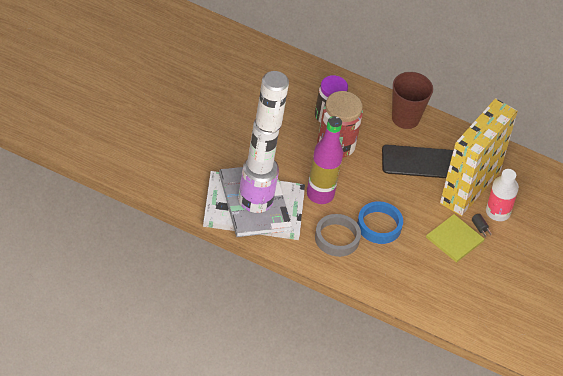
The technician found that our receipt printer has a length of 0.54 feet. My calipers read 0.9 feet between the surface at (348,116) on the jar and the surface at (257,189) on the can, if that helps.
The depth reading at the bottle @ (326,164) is 16.6 feet.
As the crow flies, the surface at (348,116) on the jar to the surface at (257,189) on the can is 0.9 feet.
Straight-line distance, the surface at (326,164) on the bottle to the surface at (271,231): 0.6 feet.
